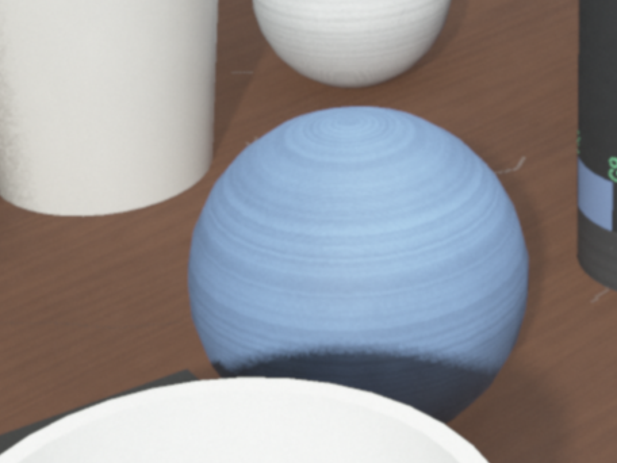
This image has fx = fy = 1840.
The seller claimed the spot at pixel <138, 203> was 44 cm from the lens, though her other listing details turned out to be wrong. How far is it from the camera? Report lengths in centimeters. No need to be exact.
47 cm.

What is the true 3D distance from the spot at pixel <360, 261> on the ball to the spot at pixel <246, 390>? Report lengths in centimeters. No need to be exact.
9 cm.

